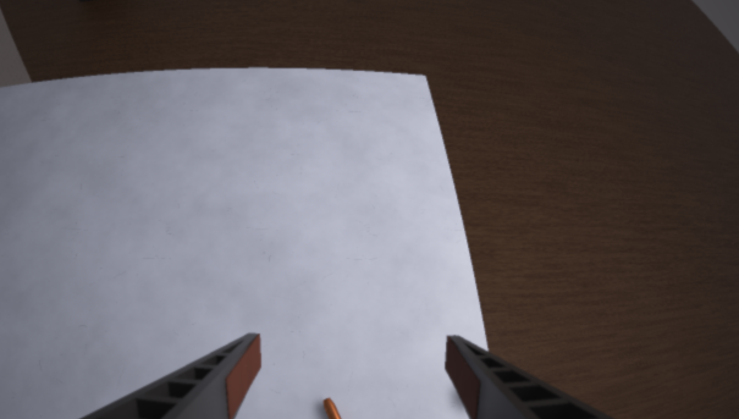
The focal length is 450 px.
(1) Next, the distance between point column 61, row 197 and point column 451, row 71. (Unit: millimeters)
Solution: They're about 1933 mm apart.
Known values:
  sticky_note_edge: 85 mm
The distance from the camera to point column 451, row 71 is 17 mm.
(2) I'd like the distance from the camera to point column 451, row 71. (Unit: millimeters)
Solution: 17 mm can't be right. It looks like about 2087 mm.
